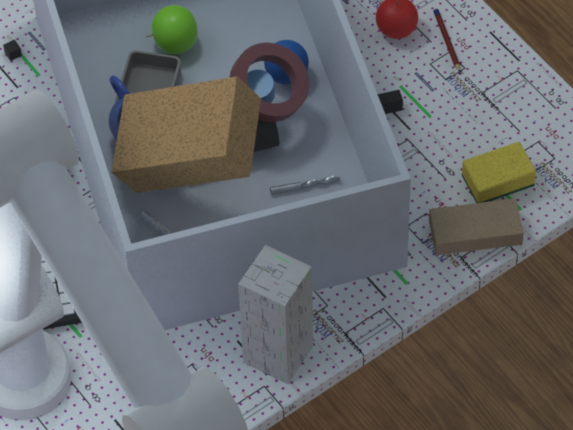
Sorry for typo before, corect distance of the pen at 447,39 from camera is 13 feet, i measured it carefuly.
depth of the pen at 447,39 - 13 feet
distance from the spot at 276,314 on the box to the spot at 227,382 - 0.6 feet
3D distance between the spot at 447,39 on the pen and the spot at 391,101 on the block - 0.5 feet
